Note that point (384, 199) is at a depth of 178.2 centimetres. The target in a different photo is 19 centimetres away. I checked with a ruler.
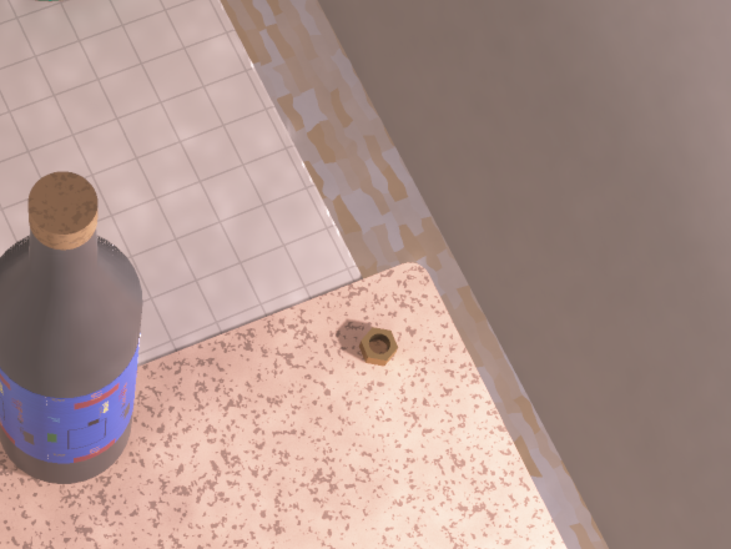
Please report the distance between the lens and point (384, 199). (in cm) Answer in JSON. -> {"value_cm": 178.2}
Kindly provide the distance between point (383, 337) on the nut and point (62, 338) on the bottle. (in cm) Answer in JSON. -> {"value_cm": 23.2}
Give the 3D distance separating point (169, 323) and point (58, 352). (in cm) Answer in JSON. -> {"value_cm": 18.8}
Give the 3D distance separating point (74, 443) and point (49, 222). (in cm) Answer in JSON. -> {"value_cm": 18.6}
